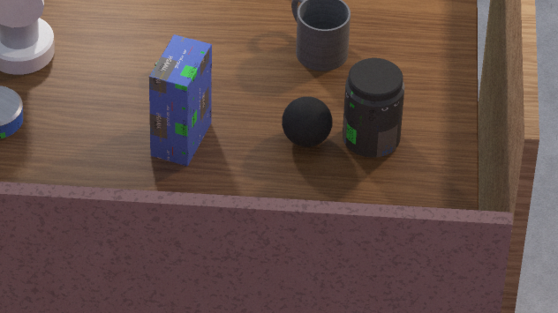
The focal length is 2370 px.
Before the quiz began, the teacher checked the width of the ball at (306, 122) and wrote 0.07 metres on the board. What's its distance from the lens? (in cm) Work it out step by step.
Actual size ~ 7.0 cm, as given
Opposite edges: (289, 104), (324, 138)
Size in pixels = sqrt((324 - 289)**2 + (138 - 104)**2) = 49 px
Distance from the camera = focal length * actual size / size in pixels = 2370 * 7.0 / 49 = 338.6 cm
